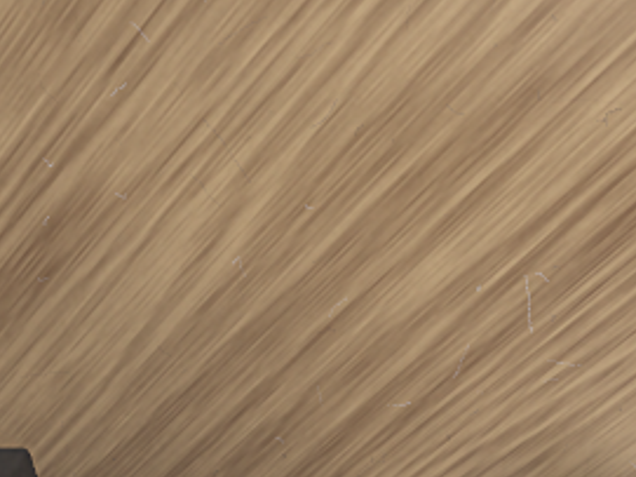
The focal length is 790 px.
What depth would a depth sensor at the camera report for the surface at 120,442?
20.9 cm.

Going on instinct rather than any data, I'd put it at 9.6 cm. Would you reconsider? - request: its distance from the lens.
20.9 cm.

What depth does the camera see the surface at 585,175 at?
16.1 cm.

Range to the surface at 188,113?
17.1 cm.

